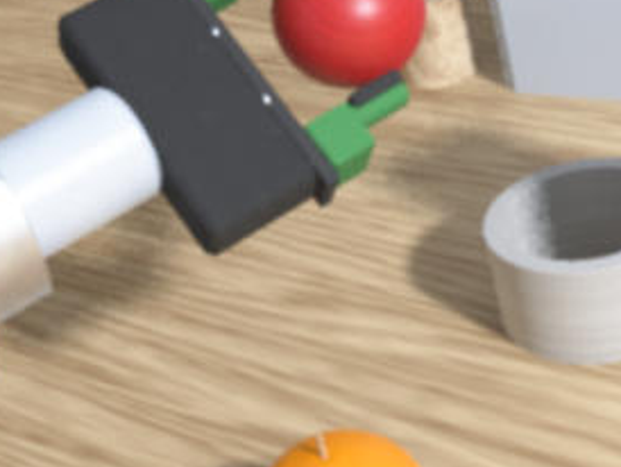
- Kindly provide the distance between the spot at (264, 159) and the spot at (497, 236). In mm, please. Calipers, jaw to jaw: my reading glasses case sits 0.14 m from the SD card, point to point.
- 153 mm
